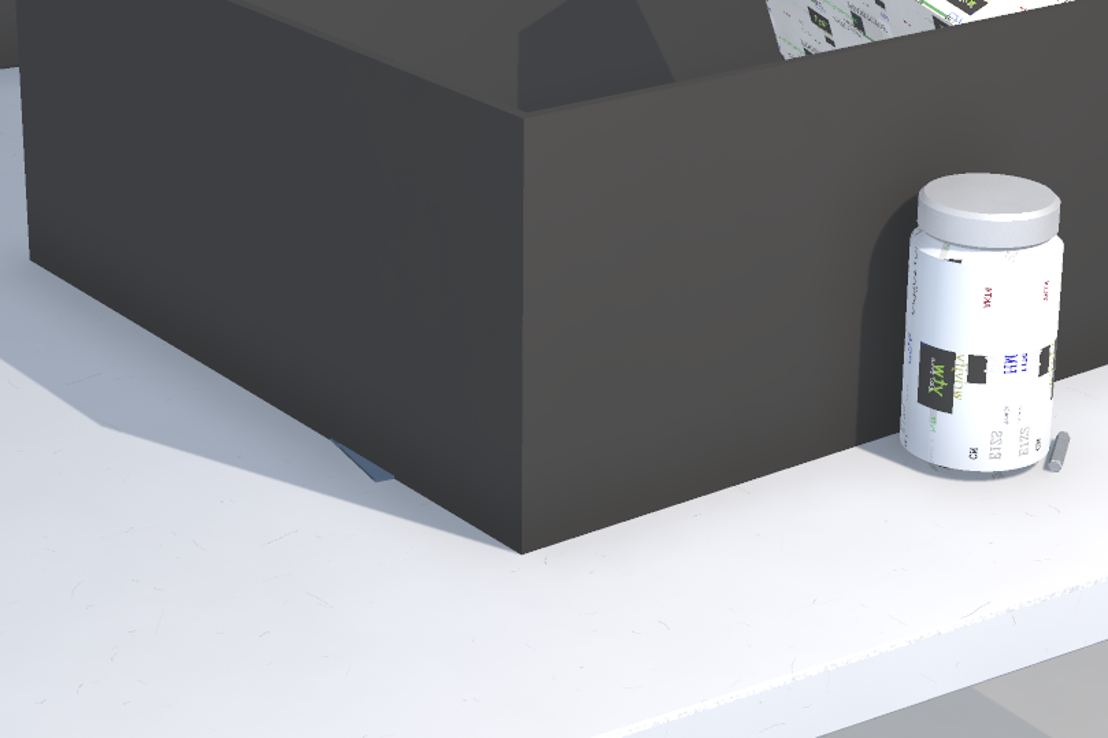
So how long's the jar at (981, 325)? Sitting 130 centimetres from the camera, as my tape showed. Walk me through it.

Depth: about 130.0 cm (given)
Edge pixels: (972, 478), (990, 175)
Size in pixels = sqrt((990 - 972)^2 + (478 - 175)^2) = 304 px
Focal length: about 2730 px
Actual size = depth * size in pixels / focal length = 130.0 * 304 / 2730 = 14.5 cm
